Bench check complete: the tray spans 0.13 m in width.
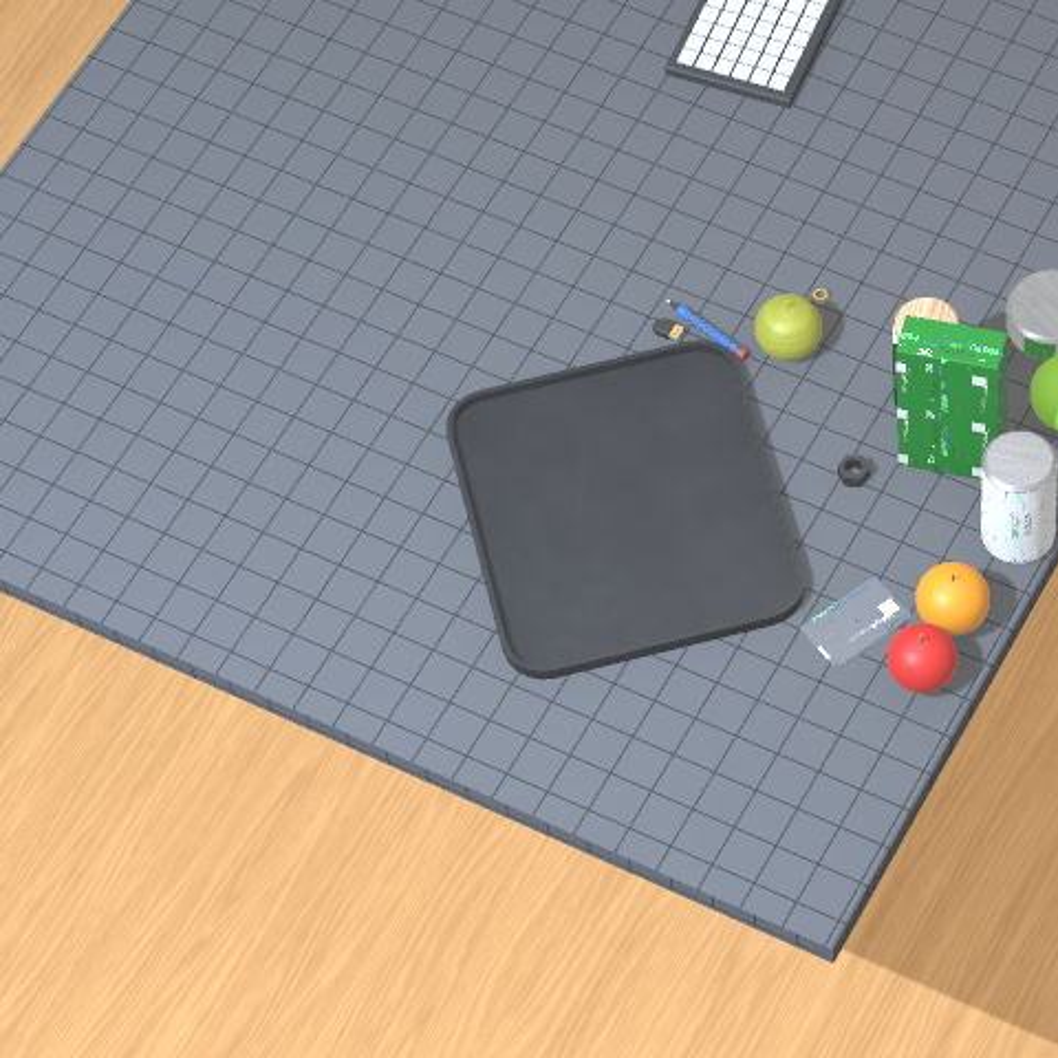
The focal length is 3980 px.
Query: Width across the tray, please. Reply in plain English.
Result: For the tray, the width is 0.13 m.
